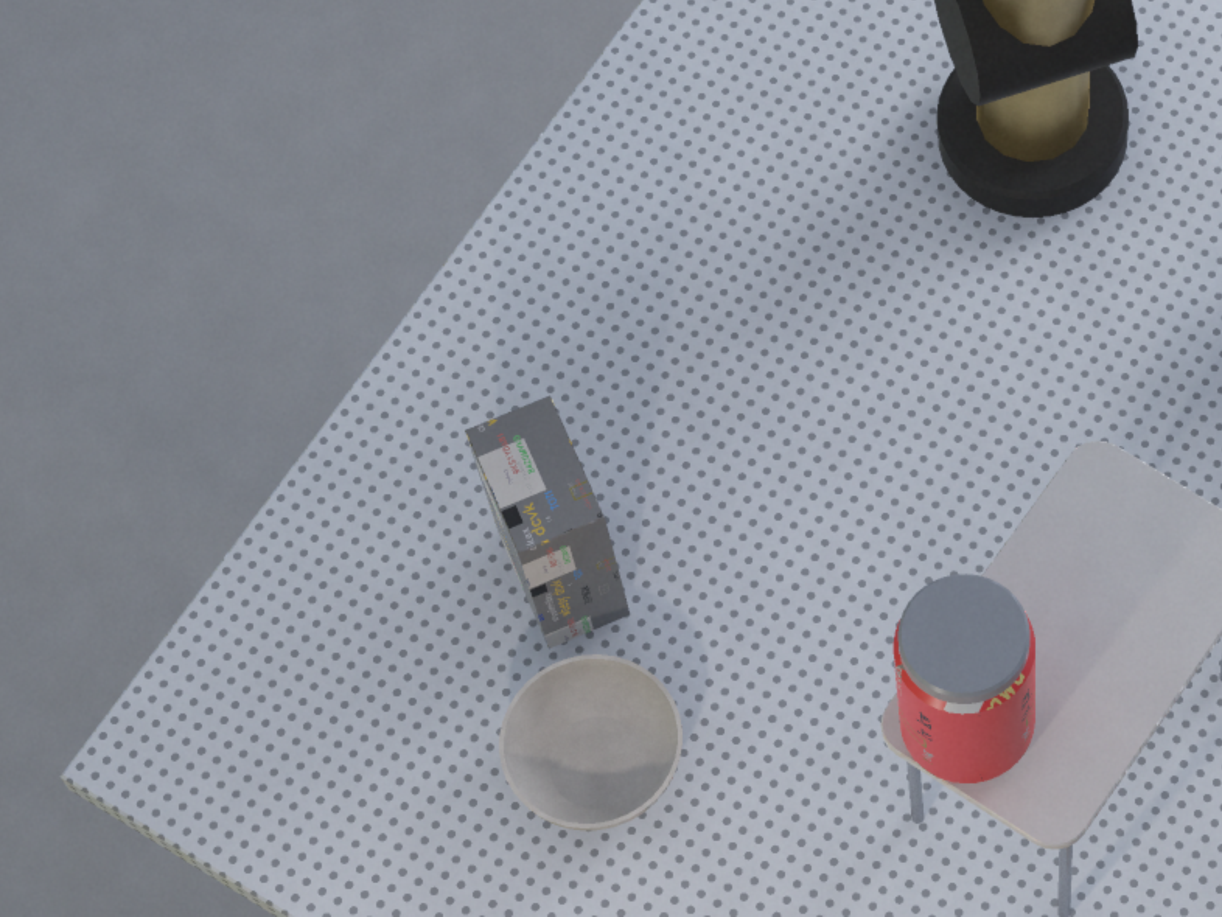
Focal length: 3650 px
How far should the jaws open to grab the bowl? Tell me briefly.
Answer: Approximately 0.12 metres.
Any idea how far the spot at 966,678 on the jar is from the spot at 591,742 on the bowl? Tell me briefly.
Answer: ~0.43 metres
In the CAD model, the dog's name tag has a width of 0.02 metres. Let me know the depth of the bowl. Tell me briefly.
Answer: About 2.42 metres.
